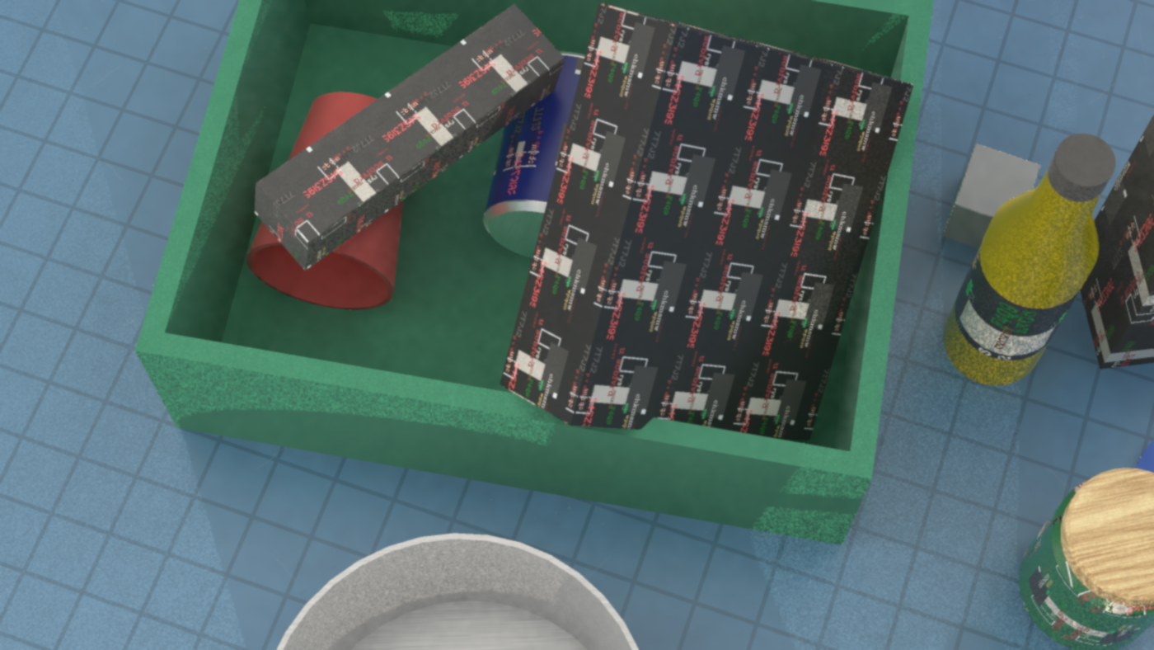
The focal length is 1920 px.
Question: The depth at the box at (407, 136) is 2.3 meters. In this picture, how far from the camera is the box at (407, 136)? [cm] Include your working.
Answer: Distance: about 230.0 cm (from the question)
No estimate is needed, so the answer is 230.0 cm.
